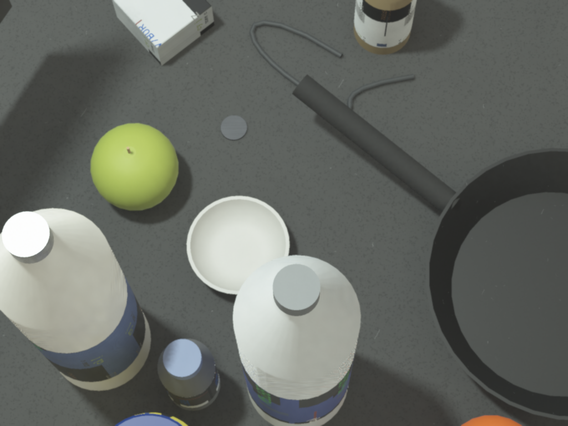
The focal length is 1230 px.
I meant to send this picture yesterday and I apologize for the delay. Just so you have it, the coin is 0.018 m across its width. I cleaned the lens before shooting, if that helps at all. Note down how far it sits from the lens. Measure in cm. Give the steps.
Actual span = 1.8 cm (as stated)
Endpoints: (220, 127), (247, 127)
Apparent span = 247 - 220 = 27 px
Distance = focal length * actual span / apparent span = 1230 * 1.8 / 27 = 82.0 cm
